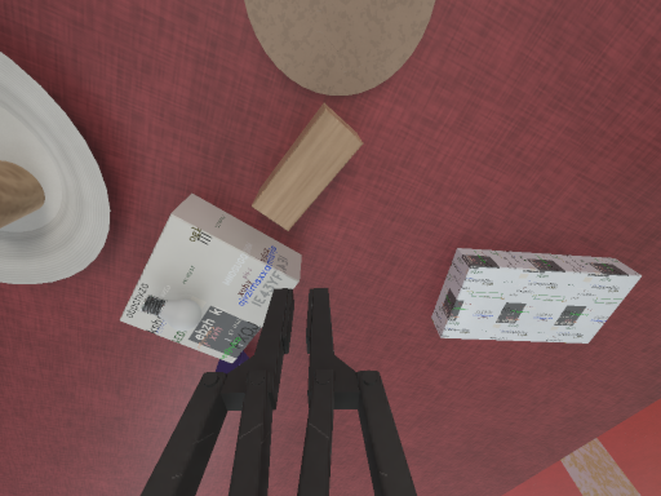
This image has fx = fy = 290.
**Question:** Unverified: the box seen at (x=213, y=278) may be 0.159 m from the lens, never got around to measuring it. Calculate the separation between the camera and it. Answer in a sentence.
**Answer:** It's roughly 0.194 m from the lens.

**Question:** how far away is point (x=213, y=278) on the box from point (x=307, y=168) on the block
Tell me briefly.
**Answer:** Roughly 0.097 m in a straight line.

